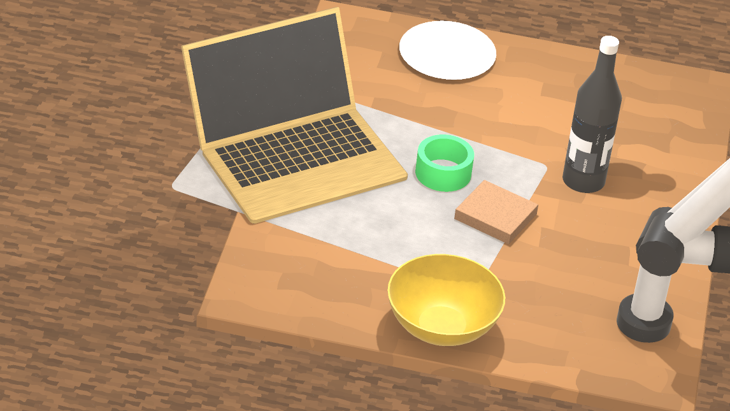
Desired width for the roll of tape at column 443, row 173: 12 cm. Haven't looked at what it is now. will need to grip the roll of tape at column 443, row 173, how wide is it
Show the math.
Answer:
Distance ≈ 369.4 cm
Opposite edges: (416, 159), (472, 167)
Apparent span = sqrt((472 - 416)^2 + (167 - 159)^2) = 57 px
Focal length ≈ 2140 px
Real span = distance * apparent span / focal length = 369.4 * 57 / 2140 = 9.8 cm
